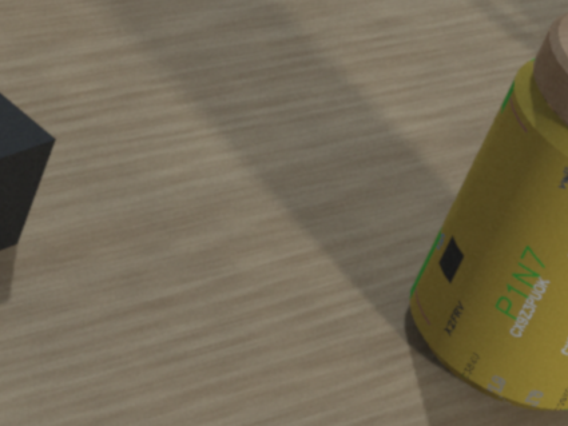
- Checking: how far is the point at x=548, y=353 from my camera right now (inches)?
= 28
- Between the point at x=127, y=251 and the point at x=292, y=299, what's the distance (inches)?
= 2
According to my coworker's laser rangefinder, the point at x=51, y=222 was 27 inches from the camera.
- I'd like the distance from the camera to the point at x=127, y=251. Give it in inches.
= 27
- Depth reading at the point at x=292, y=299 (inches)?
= 27
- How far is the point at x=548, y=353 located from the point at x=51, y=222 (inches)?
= 6
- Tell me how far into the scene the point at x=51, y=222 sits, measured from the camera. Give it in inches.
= 27
